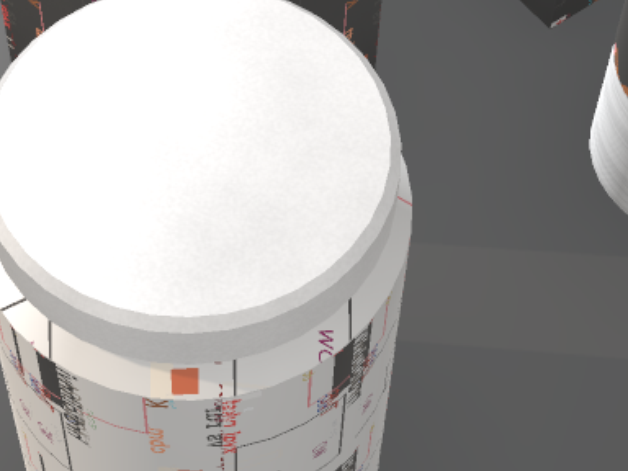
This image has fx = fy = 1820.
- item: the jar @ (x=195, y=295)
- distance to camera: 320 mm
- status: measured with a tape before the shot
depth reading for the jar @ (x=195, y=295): 320 mm
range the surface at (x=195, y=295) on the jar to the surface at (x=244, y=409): 30 mm
